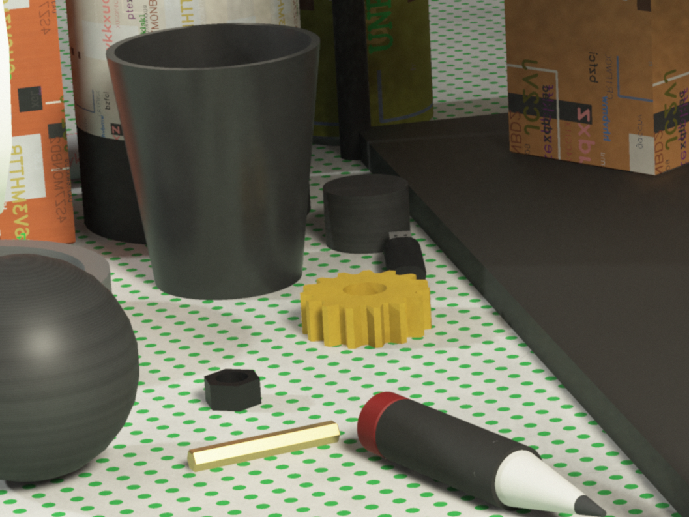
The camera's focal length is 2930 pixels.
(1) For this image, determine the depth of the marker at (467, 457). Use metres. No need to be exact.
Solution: 0.82
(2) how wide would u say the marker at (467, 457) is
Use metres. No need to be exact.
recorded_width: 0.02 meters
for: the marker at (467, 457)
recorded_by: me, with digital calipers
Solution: 0.02
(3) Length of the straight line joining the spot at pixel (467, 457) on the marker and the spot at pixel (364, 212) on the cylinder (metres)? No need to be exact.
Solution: 0.28
